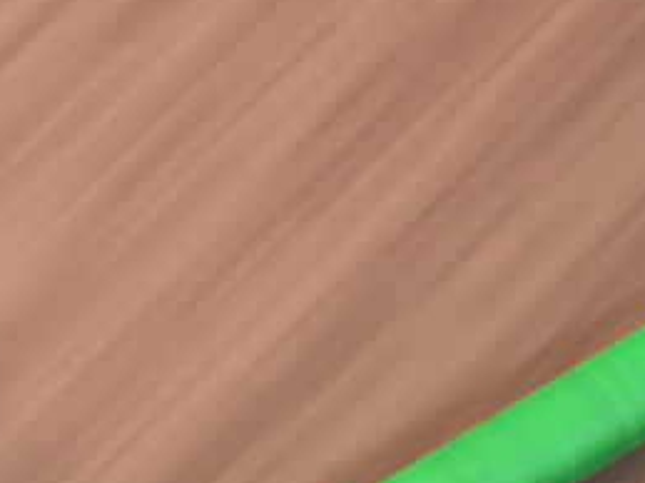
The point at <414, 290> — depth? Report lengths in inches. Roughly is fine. 5
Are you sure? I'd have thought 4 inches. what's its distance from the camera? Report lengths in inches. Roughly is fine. 5
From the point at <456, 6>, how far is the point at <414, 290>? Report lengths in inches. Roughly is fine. 1
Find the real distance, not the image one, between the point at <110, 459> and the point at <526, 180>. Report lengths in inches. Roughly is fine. 2
